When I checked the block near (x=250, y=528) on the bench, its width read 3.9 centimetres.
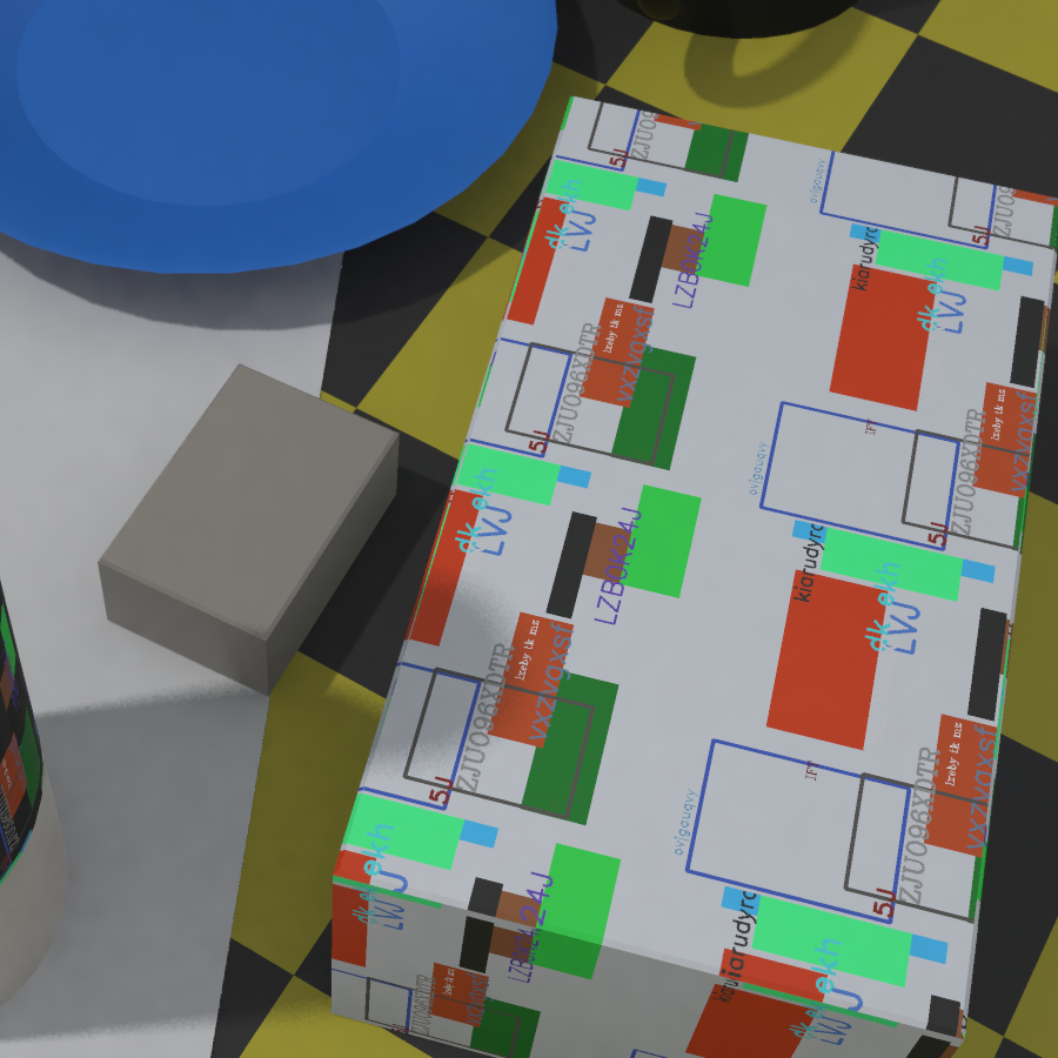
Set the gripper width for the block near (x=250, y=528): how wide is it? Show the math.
Physical size: about 3.9 cm (your figure)
There's nothing to calculate: the width is 3.9 cm.
